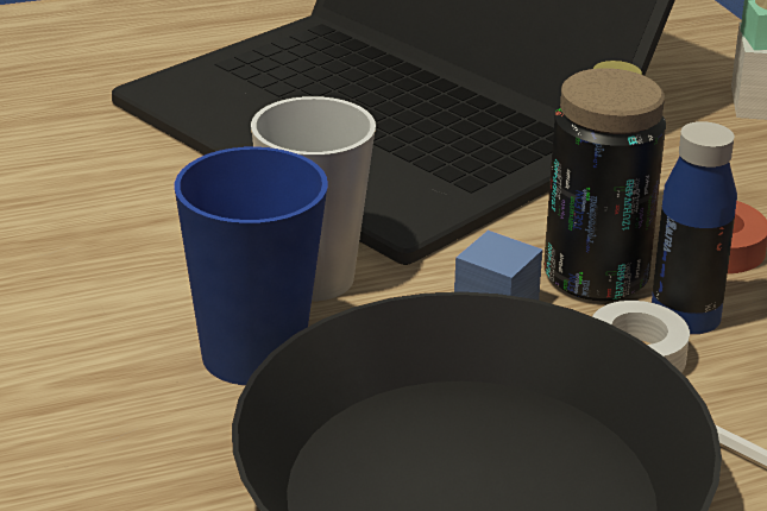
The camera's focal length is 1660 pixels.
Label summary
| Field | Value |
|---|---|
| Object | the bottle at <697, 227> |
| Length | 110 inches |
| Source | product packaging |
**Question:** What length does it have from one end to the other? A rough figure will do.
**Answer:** Roughly 5 inches. The 110 inches figure must have the wrong number or unit.

